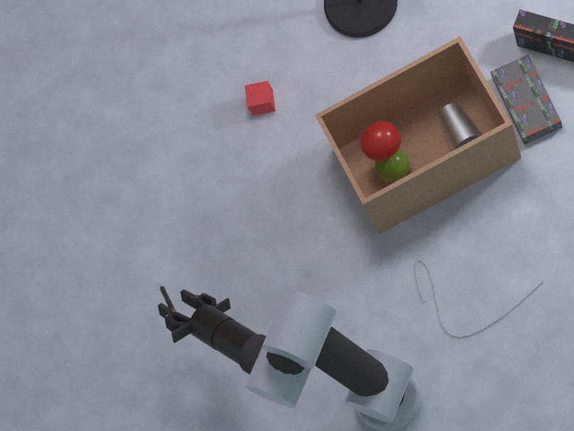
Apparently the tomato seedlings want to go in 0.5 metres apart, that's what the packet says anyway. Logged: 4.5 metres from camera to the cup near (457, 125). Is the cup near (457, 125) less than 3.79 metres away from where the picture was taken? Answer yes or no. no
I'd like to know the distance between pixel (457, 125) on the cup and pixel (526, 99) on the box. around 0.19 metres
